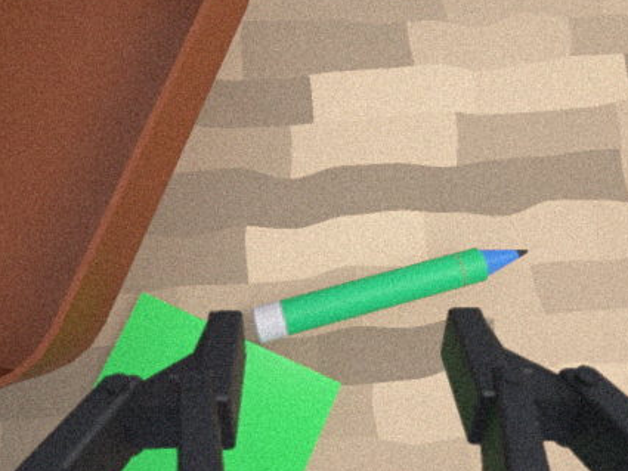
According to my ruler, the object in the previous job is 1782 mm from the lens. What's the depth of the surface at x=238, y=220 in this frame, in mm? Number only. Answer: 263
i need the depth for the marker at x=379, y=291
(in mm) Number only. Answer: 245
